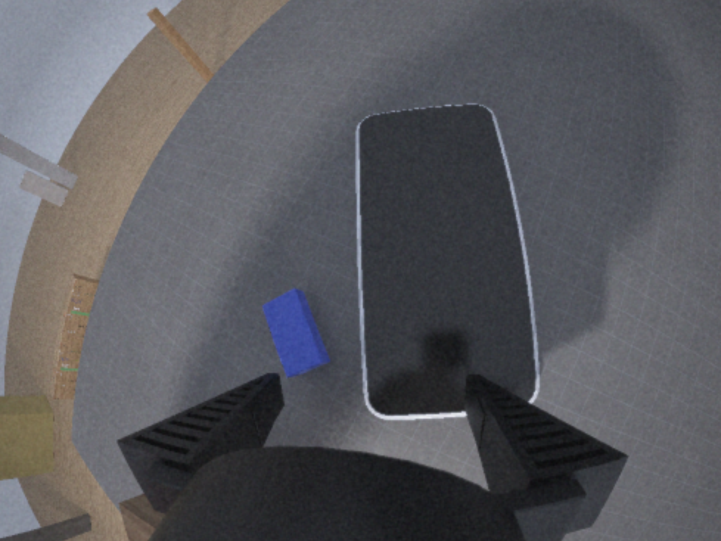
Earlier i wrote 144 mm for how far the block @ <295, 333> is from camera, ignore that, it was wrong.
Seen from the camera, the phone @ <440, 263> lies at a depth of 123 mm.
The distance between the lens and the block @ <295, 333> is 129 mm.
